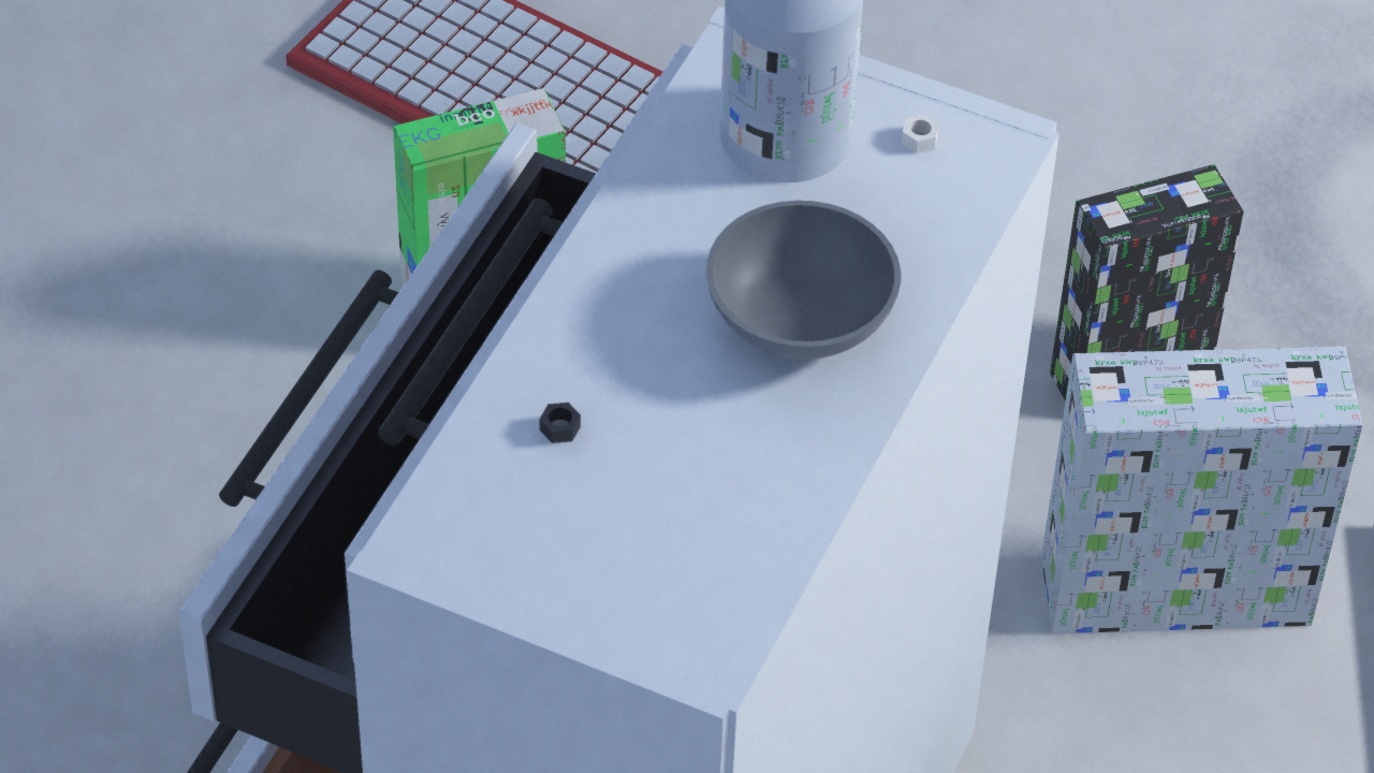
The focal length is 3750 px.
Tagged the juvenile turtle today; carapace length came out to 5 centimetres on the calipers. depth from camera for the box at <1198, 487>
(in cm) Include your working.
Actual size ≈ 17.1 cm
Edge pixels: (1051, 493), (1346, 485)
Size in the image = sqrt((1346 - 1051)^2 + (493 - 485)^2) = 295 px
Depth = focal length * actual size / size in the image = 3750 * 17.1 / 295 = 217.4 cm
